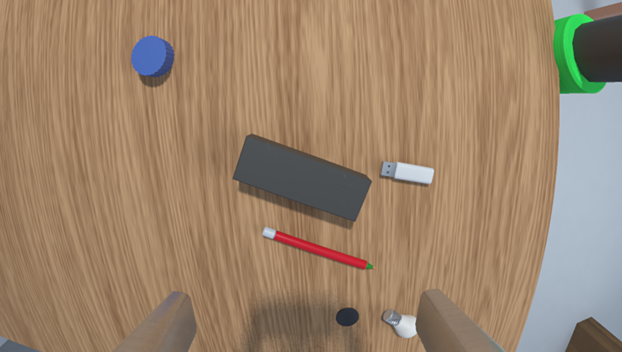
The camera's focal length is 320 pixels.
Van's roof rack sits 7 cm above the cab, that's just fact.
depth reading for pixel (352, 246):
29 cm
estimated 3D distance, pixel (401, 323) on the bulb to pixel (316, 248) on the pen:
12 cm
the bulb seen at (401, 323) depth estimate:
28 cm
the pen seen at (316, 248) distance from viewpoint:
28 cm
